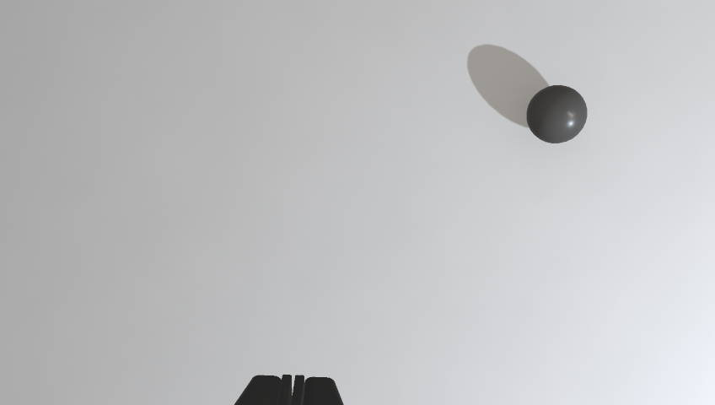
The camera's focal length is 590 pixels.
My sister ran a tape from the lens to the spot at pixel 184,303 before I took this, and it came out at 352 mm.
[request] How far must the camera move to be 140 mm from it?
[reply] 212 mm
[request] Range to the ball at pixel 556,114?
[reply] roughly 315 mm
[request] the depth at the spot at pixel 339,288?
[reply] roughly 351 mm
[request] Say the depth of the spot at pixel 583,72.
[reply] roughly 345 mm
